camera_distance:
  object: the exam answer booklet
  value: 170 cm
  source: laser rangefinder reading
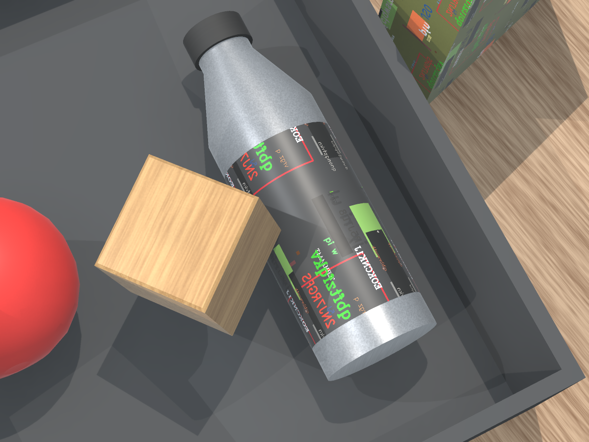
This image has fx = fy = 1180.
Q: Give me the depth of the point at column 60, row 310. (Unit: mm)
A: 478 millimeters.
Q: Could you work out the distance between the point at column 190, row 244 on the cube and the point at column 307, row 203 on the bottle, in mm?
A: 66 millimeters.
